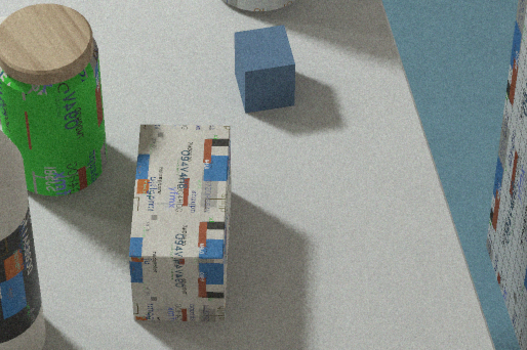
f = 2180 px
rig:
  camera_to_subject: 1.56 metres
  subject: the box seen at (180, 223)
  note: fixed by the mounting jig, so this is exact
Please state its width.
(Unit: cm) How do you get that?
Depth = 156.0 cm (given)
Edges: (133, 220), (229, 225)
Span in the image = √((229 − 133)² + (225 − 220)²) = 96 px
Physical span = depth × span in the image / focal length = 156.0 × 96 / 2180 = 6.9 cm
